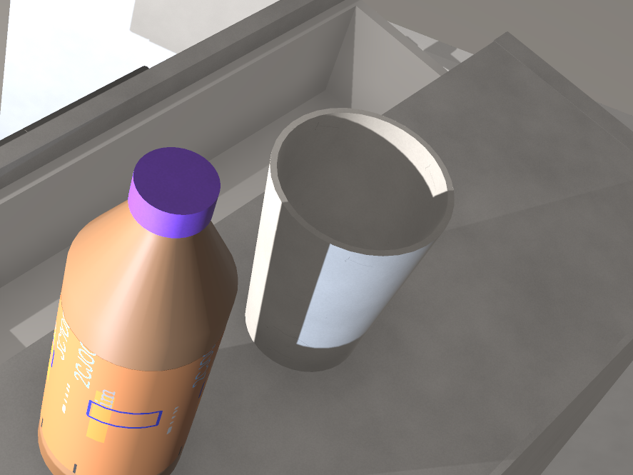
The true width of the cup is 0.075 m.
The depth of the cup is 0.609 m.
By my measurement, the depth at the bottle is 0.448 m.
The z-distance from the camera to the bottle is 0.448 m.
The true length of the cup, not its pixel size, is 0.128 m.
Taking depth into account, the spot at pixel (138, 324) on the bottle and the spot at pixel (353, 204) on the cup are 0.182 m apart.
